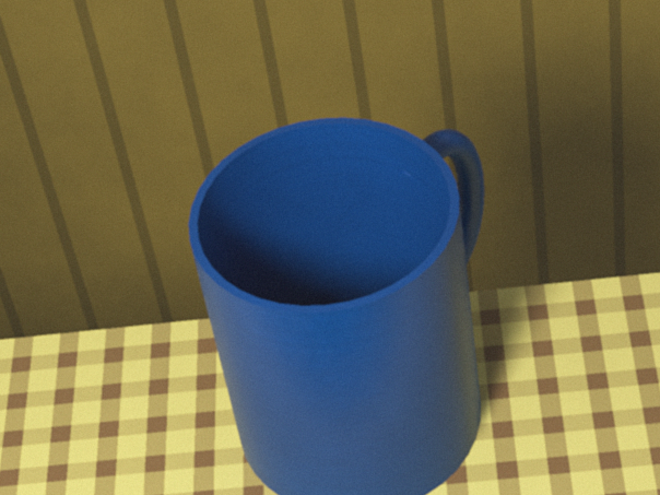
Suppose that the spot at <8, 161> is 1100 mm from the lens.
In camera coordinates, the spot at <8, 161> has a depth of 1100 mm.
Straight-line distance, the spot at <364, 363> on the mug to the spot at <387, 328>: 15 mm.
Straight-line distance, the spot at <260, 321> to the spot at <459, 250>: 69 mm.
